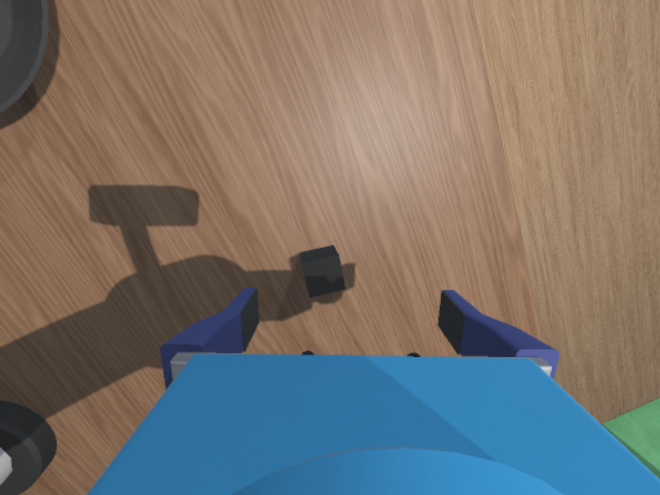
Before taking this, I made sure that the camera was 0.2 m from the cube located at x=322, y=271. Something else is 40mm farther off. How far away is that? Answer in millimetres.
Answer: 240mm
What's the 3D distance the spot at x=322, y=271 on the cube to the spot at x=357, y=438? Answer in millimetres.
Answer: 146mm
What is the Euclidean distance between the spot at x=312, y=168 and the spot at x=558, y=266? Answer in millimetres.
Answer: 1130mm
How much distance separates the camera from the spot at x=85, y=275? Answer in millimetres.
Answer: 205mm
